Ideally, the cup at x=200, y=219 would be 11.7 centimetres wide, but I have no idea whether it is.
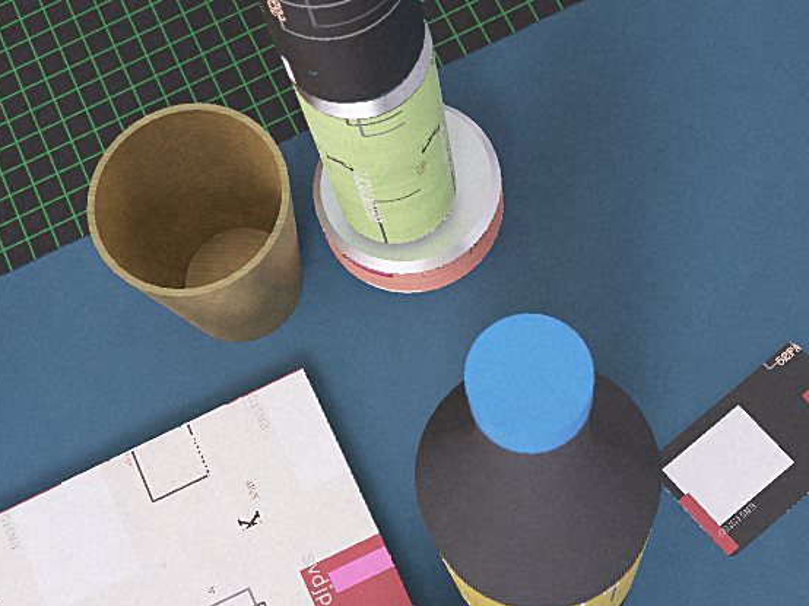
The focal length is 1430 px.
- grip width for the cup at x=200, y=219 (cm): 10.5
